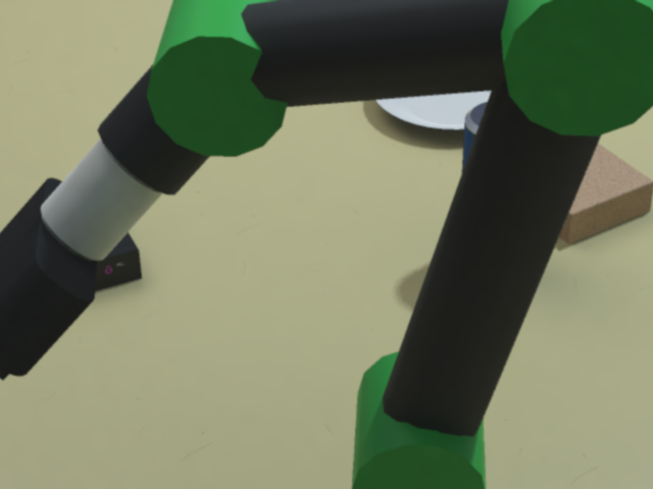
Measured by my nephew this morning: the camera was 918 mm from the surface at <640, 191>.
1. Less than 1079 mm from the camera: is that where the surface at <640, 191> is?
Yes.
